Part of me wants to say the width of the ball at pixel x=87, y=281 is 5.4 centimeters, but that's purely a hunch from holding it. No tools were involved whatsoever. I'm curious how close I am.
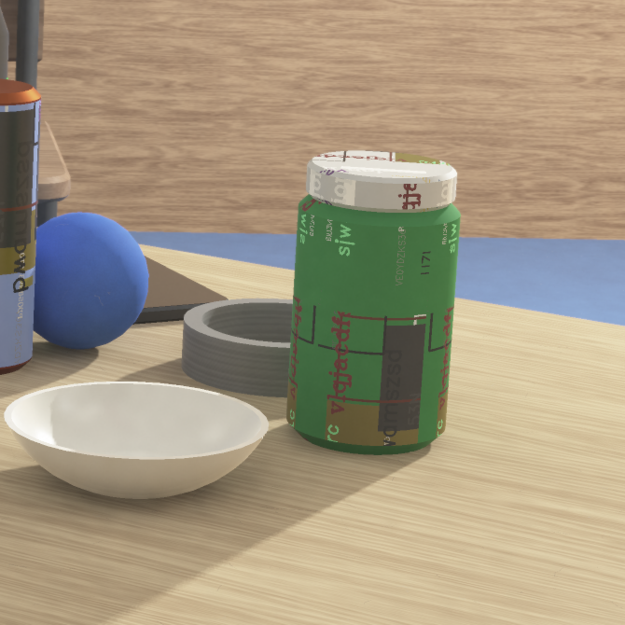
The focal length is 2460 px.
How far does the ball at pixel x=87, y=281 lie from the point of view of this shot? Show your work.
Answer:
True size ≈ 5.5 cm
Edge pixels: (34, 280), (147, 280)
Apparent size = 147 - 34 = 113 px
Distance = focal length · true size / apparent size = 2460 · 5.5 / 113 = 119.7 cm
